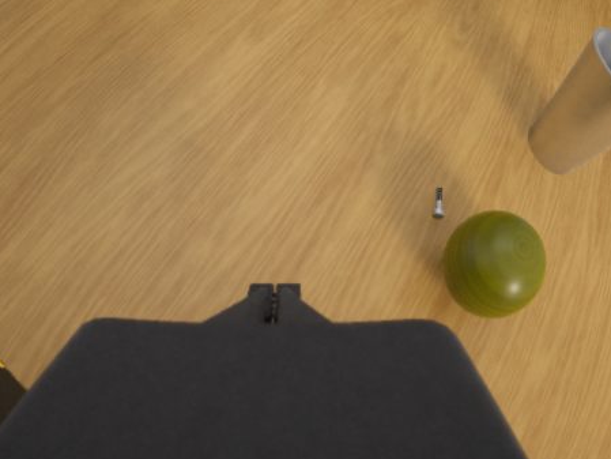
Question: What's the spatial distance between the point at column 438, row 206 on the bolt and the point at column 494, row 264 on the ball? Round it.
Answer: 7 centimeters

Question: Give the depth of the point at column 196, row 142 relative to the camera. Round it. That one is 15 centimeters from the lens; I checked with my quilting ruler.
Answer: 15 centimeters

